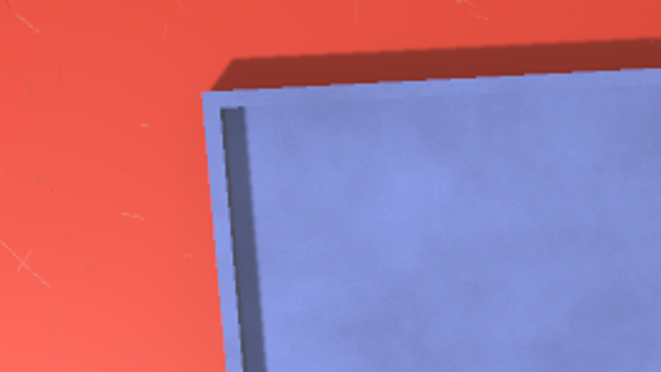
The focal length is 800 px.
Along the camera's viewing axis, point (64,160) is 34cm out.
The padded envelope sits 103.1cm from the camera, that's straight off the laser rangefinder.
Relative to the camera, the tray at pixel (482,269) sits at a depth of 32.9cm.
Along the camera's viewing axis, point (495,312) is 33cm out.
